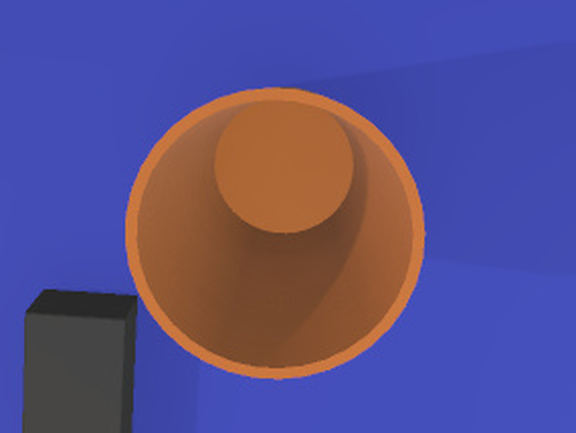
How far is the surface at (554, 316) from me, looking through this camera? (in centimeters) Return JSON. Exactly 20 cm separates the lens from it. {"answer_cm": 20}
